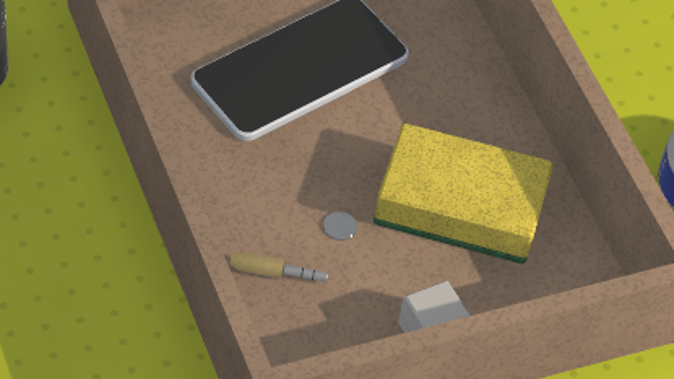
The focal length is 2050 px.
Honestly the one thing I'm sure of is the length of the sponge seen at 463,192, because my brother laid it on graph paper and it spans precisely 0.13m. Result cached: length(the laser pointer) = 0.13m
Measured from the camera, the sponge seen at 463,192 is 1.72m away.
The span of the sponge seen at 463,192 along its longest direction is 0.13m.
